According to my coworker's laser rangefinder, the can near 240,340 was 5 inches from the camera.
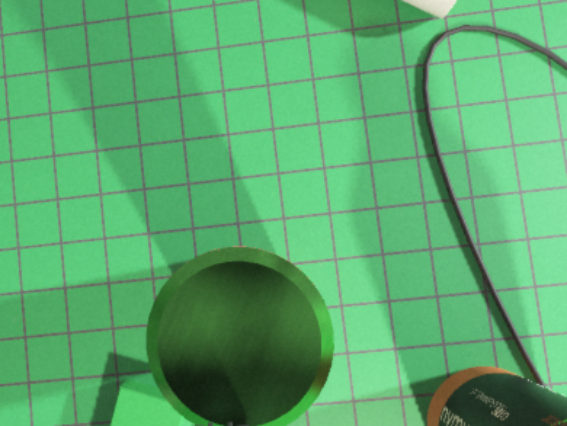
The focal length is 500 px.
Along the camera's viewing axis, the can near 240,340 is 5 inches out.
